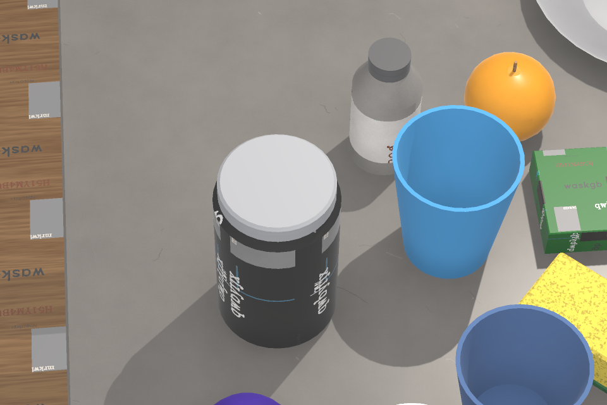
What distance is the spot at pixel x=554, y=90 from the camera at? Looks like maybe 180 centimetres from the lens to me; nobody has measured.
130.8 centimetres
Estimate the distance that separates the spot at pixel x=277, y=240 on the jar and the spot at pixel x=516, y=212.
24.7 centimetres
